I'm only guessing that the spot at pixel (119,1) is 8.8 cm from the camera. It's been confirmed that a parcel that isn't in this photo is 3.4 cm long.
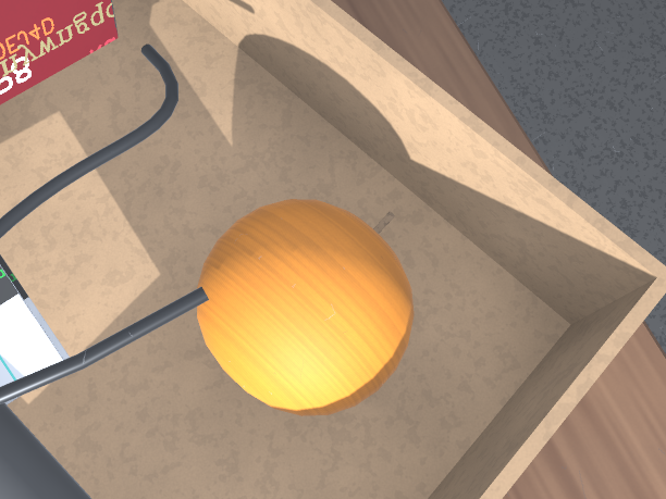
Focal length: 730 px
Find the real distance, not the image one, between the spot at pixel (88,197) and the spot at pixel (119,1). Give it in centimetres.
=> 8.6 cm.
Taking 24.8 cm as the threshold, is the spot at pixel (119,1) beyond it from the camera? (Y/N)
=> Y.
